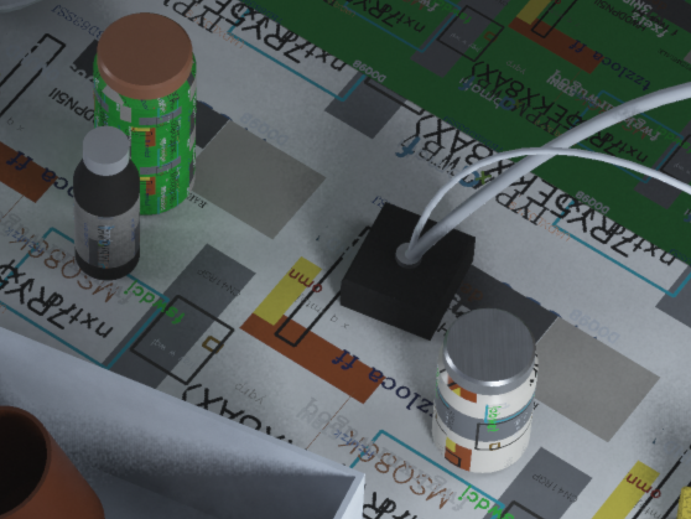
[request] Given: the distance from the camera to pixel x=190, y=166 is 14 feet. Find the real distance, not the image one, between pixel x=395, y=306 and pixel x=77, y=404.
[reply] 1 foot
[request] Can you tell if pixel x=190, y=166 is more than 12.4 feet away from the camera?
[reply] yes
